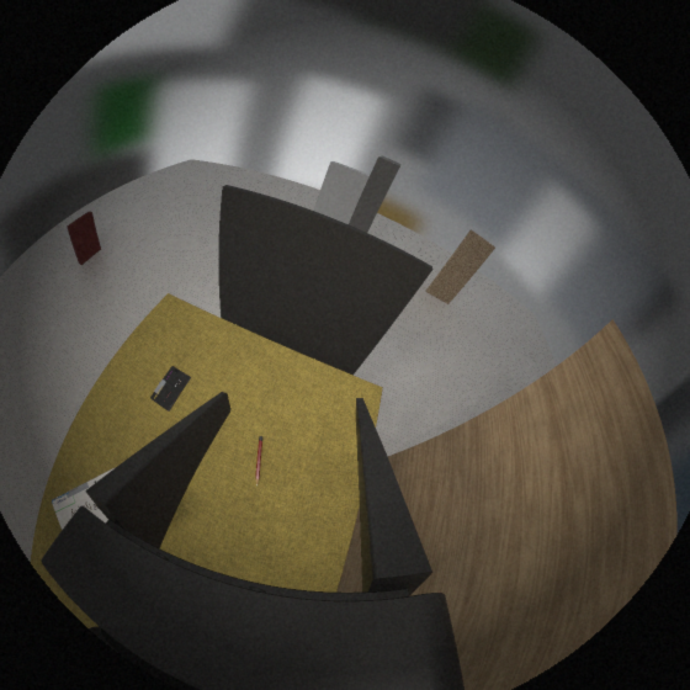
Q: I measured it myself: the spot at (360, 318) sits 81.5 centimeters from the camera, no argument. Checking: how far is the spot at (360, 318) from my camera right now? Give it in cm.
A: You said it's 81.5cm.
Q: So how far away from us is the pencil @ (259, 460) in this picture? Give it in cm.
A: The depth is 39.3cm.
